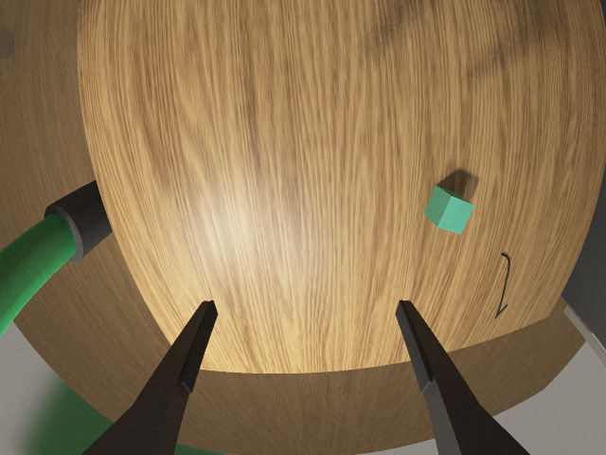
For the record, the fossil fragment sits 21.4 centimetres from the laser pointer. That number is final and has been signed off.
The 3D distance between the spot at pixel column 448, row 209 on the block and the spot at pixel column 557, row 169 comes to 21.7 centimetres.
